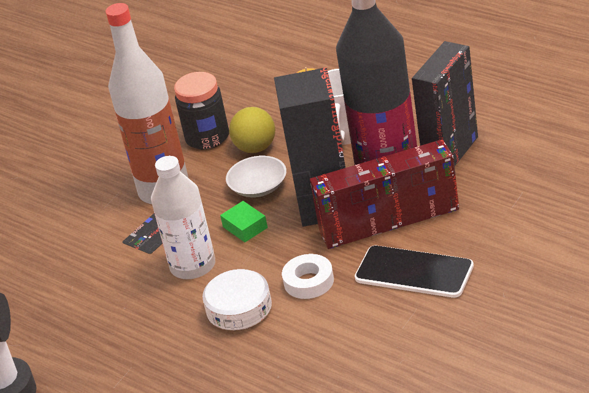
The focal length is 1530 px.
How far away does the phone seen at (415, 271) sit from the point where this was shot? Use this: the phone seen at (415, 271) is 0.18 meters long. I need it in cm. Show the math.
Real size = 18.0 cm (your figure)
Edges: (361, 262), (467, 279)
Size in the image = sqrt((467 - 361)**2 + (279 - 262)**2) = 107 px
Depth = focal length * real size / size in the image = 1530 * 18.0 / 107 = 257.4 cm
